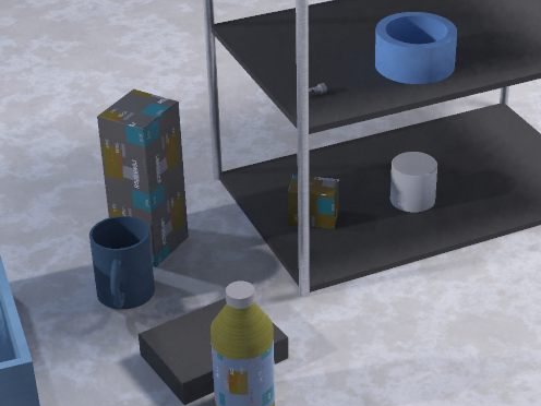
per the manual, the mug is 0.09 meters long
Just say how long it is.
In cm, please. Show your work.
True size = 9.0 cm (given)
So the length is 9.0 cm.
